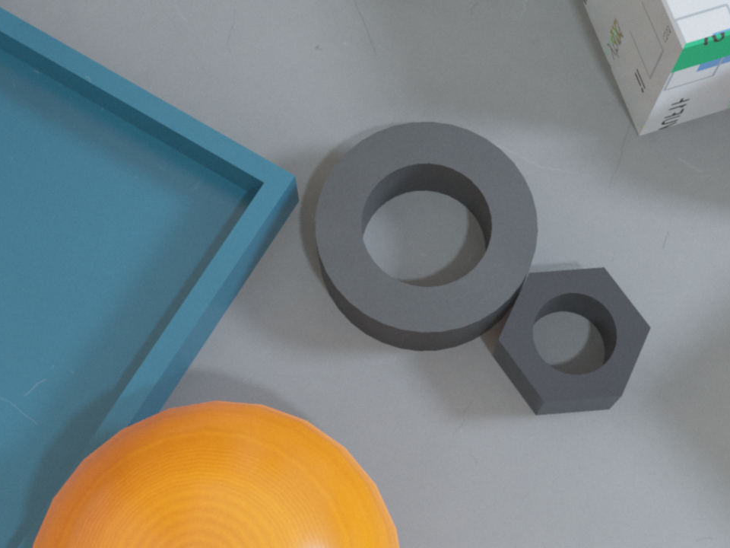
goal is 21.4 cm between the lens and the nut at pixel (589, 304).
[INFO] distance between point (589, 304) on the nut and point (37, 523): 14 cm
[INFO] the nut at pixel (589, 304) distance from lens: 31.1 cm
